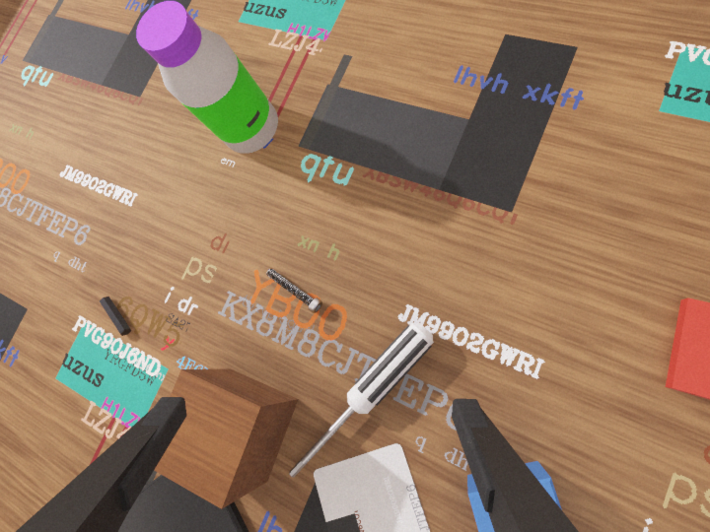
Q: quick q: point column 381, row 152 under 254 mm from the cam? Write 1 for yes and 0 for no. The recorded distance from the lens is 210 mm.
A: 1
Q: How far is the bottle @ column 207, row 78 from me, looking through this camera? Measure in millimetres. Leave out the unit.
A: 177
